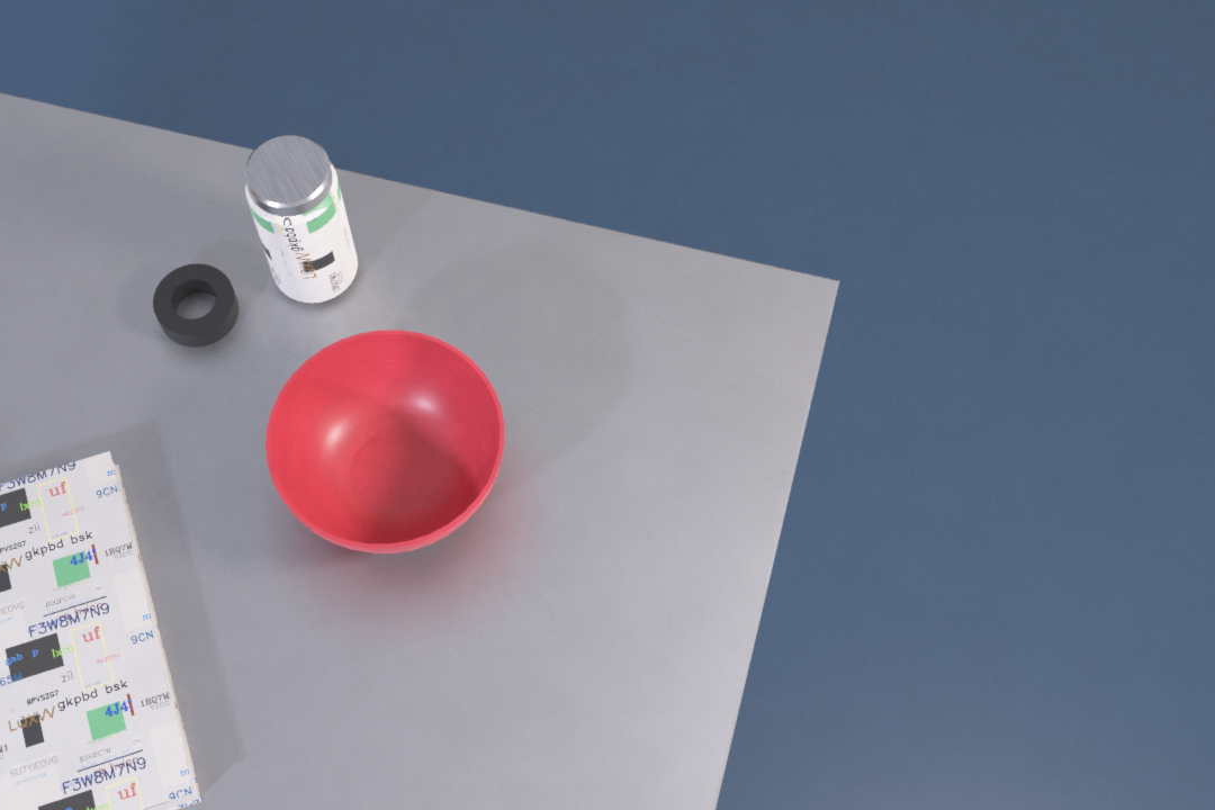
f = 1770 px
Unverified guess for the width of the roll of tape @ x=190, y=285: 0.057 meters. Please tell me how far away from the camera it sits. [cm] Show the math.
Physical span ≈ 5.7 cm
Edges: (159, 323), (232, 287)
Apparent span = √((232 - 159)² + (323 - 287)²) = 81 px
Depth = focal length · physical span / apparent span = 1770 · 5.7 / 81 = 124.6 cm
